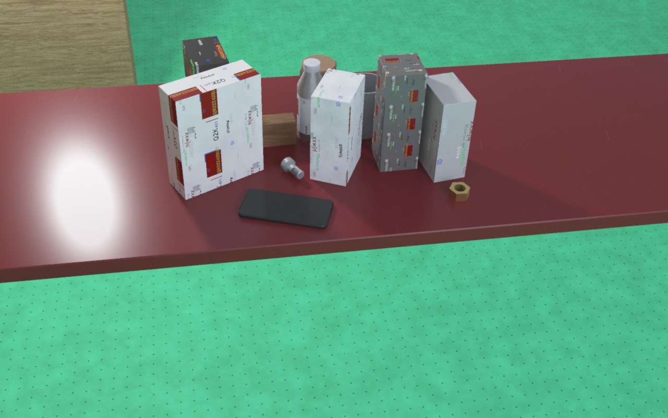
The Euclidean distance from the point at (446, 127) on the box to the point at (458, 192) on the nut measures 0.11 m.
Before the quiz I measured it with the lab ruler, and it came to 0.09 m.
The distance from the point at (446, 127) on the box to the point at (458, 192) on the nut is 0.09 m.
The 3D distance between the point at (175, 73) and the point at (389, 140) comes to 1.66 m.
